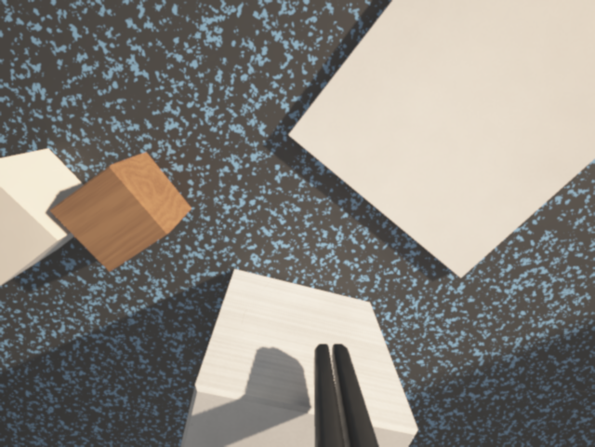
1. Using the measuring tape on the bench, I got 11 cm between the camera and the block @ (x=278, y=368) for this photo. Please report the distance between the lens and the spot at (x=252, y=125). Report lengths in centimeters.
13.7 cm
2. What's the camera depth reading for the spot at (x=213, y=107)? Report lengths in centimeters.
13.4 cm
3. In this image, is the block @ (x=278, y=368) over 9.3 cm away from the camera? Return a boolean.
true
